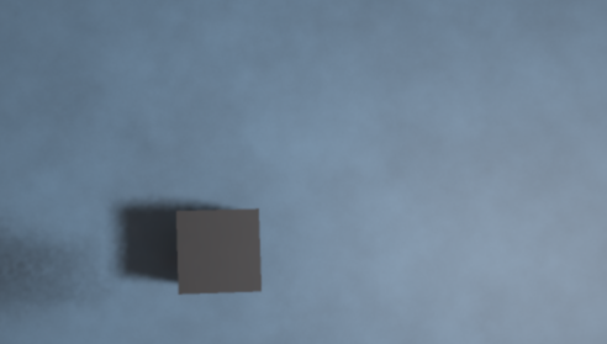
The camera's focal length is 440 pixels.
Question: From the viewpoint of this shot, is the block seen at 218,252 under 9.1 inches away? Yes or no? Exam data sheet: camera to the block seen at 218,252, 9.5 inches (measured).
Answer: No

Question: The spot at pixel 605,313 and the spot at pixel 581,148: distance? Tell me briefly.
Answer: I get 4.5 inches.

